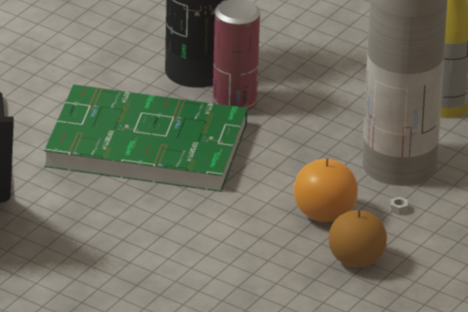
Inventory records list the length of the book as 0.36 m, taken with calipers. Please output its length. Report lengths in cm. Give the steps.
Real span = 36.0 cm, as given
Answer: 36.0 cm
